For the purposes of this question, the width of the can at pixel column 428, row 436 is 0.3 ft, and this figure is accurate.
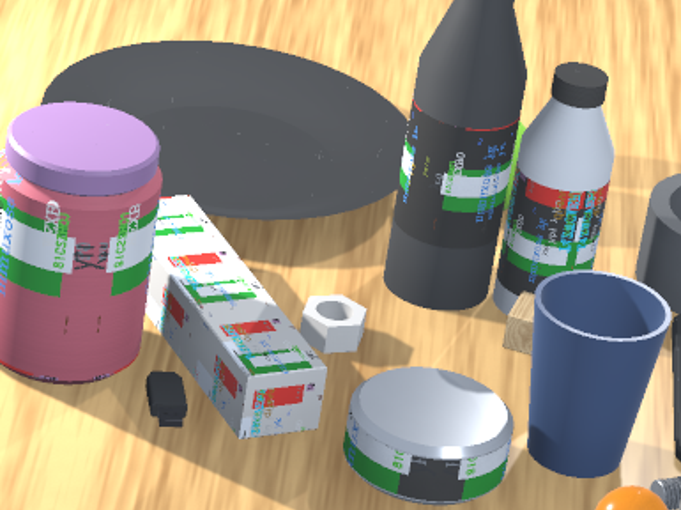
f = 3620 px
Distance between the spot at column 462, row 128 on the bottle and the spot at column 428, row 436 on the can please ~0.7 ft
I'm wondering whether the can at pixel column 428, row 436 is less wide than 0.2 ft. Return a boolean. False
